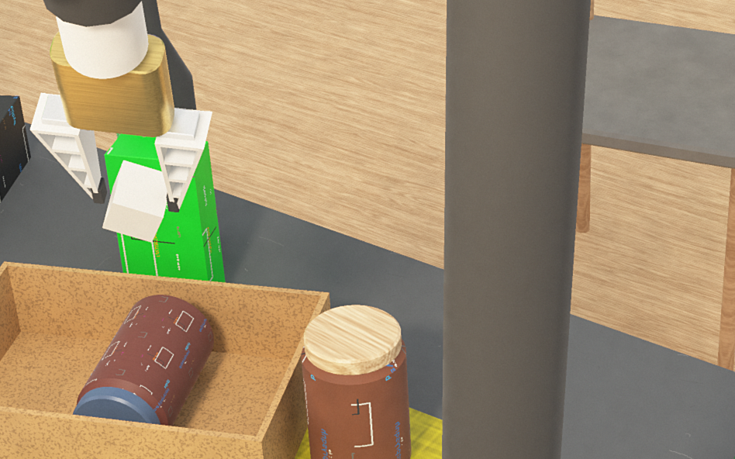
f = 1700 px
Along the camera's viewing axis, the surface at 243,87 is 3960 mm out.
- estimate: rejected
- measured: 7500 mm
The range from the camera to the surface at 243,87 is 7500 mm.
